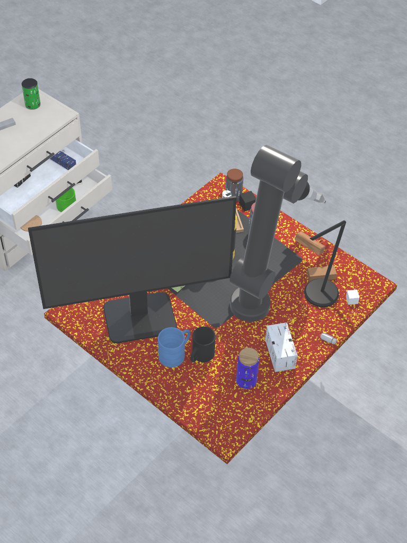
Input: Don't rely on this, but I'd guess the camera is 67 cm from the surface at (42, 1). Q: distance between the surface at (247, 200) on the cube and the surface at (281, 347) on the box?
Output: 65 cm
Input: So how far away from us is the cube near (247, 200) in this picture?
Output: 332 cm
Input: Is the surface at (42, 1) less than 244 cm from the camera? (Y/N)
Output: N
